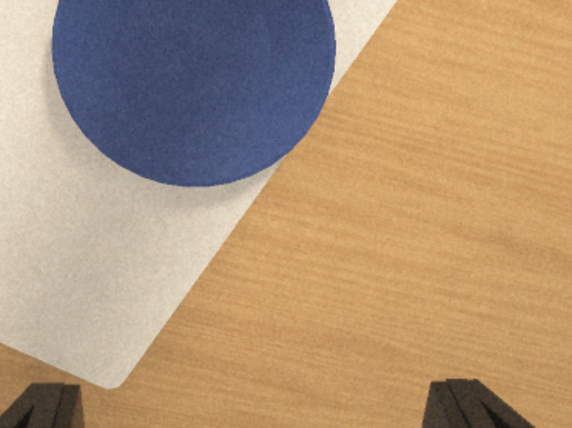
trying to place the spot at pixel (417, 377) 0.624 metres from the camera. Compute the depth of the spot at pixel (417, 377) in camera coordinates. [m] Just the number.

0.504

